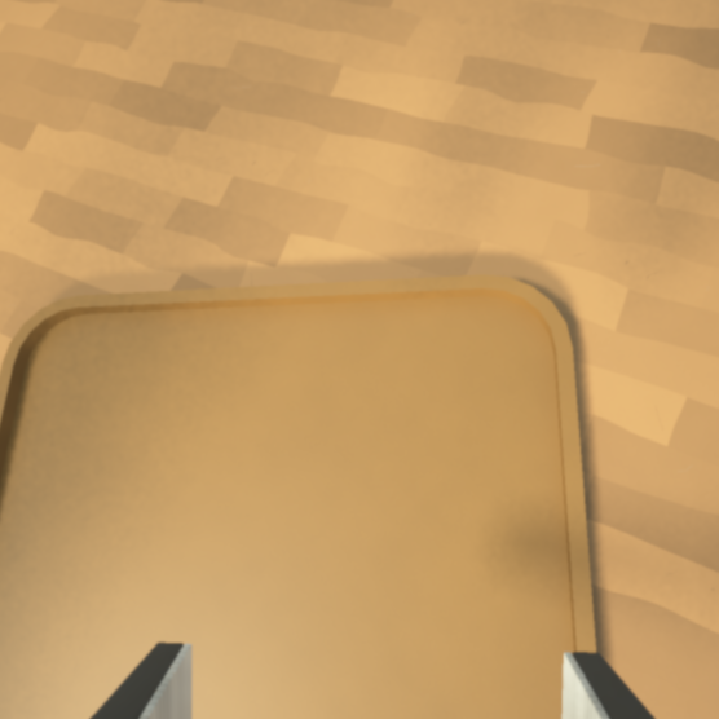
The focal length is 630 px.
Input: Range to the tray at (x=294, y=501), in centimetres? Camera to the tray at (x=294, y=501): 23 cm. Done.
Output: The depth is 23 cm.
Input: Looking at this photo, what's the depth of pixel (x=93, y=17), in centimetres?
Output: It's 34 cm away.
